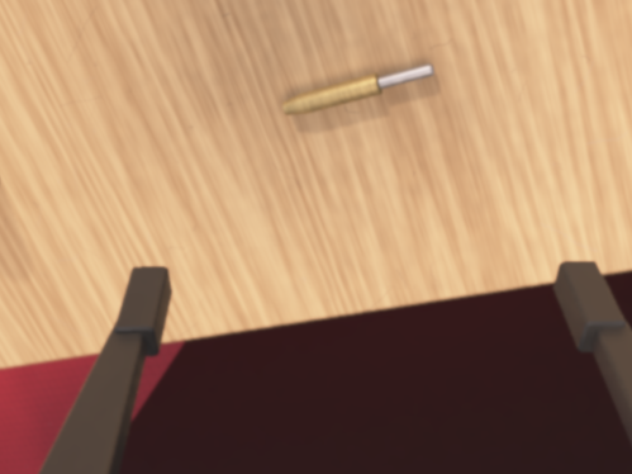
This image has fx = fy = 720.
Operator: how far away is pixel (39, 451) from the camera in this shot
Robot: 56.3 inches
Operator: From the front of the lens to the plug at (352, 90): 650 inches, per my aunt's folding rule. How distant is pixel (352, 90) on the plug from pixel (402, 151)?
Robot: 1.1 inches
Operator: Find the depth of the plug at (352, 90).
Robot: 650 inches can't be right. It looks like about 9 inches.
